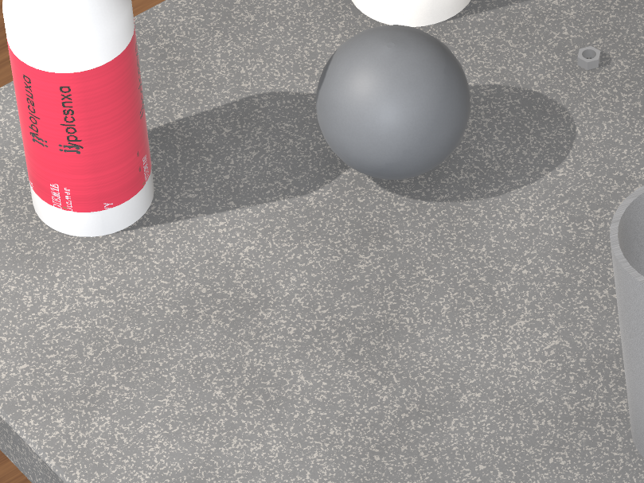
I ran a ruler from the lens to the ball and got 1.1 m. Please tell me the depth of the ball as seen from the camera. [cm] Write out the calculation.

Depth ≈ 110.0 cm (from the question)
There's nothing to calculate: the depth is 110.0 cm.
